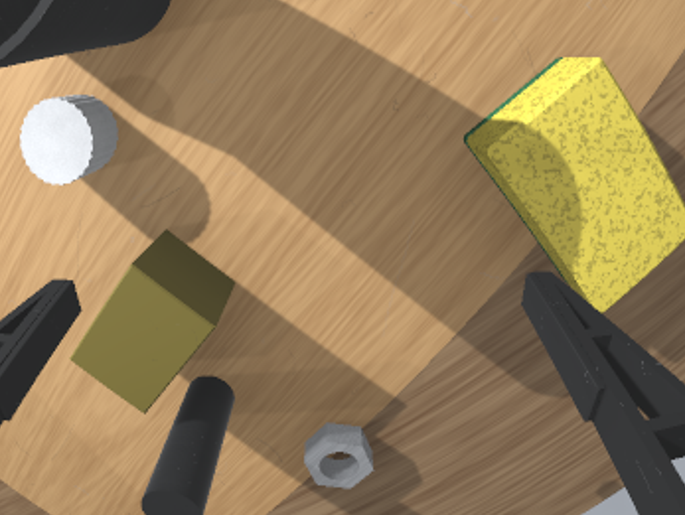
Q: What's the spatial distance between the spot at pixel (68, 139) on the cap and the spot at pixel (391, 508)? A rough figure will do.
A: Around 27 centimeters, point to point.
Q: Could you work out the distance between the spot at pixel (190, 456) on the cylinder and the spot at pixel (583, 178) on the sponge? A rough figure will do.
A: About 20 centimeters.
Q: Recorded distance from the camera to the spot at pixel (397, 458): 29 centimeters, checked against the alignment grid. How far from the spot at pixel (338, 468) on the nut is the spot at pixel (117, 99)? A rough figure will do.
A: 22 centimeters
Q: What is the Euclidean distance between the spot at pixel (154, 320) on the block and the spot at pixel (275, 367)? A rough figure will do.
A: Straight line: 8 centimeters.
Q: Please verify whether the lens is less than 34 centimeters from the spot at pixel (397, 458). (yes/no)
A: Yes
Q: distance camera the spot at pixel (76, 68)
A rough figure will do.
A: The camera is 21 centimeters from the spot at pixel (76, 68).
